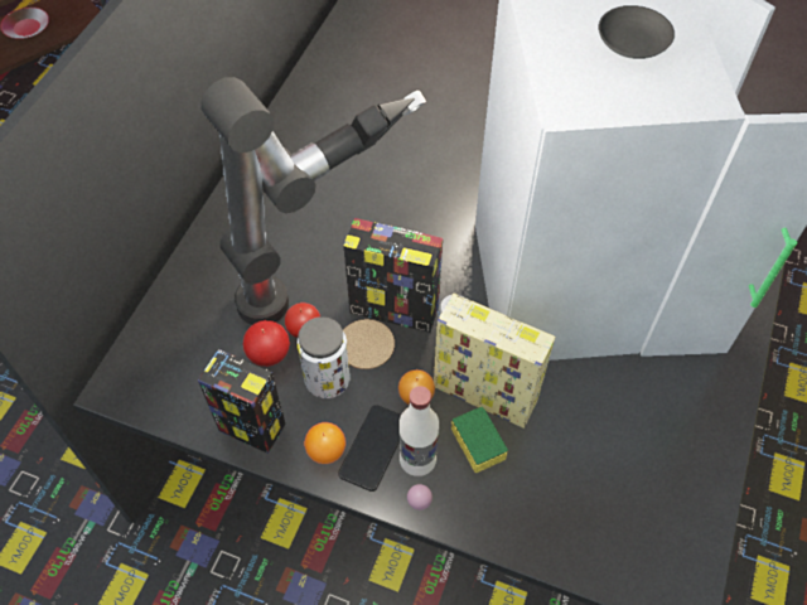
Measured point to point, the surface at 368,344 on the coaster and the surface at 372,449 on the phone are 20 centimetres apart.
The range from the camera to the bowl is 116 centimetres.
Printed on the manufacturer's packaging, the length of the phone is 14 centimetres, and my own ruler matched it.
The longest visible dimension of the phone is 14 centimetres.
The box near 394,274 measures 16 centimetres across.
